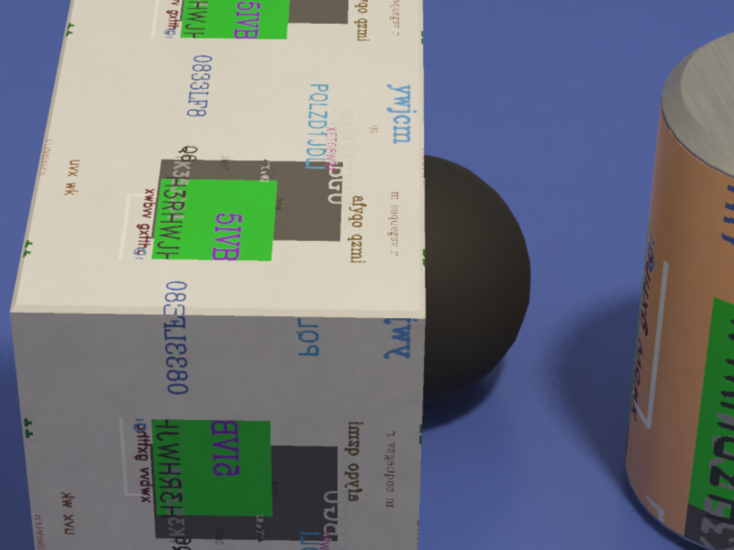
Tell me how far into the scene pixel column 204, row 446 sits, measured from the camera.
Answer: 38.2 centimeters
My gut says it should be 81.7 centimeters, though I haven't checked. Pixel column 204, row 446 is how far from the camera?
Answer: 38.2 centimeters
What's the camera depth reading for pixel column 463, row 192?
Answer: 63.6 centimeters
